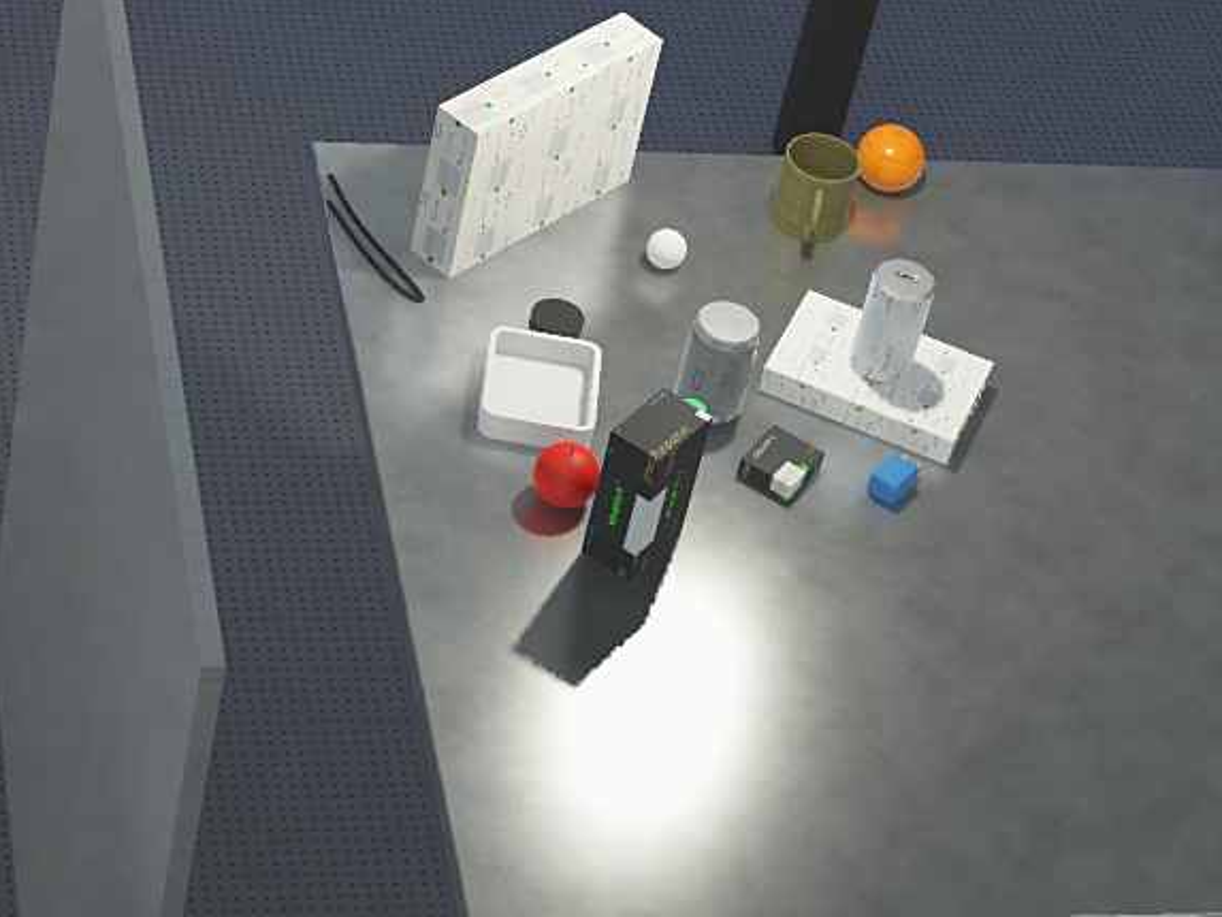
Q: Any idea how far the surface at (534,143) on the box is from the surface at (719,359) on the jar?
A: approx. 0.33 m
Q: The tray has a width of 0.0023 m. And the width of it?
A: I think there's been a mix-up: it looks like 0.12 m, not 0.0023 m.
